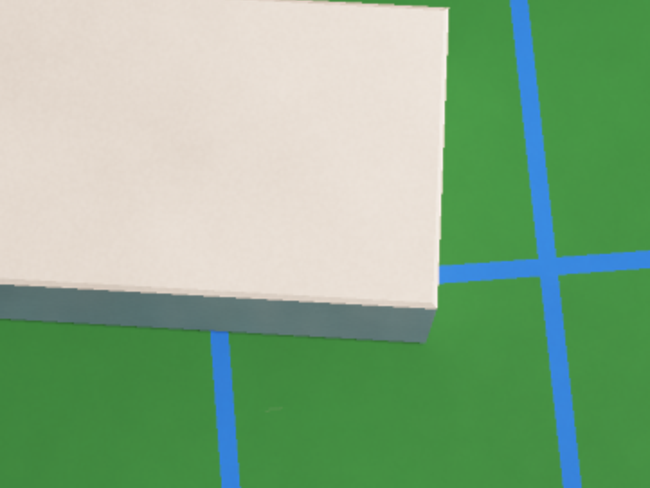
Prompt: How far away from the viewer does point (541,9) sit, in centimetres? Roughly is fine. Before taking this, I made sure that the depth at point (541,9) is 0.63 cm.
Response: I think there's been a mix-up: it looks like 46 cm, not 0.63 cm.

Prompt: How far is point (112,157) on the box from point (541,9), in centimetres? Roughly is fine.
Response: 9 cm.

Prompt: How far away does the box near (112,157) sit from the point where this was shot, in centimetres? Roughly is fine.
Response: 42 cm.

